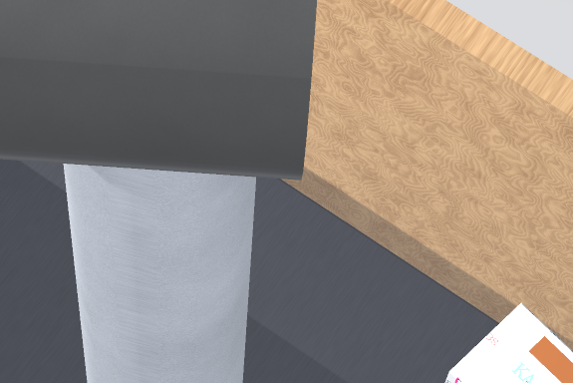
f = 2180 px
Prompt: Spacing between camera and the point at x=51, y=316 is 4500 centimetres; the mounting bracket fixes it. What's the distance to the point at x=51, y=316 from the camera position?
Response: That 4500 centimetres doesn't fit this picture. I'd estimate 144.6 centimetres.

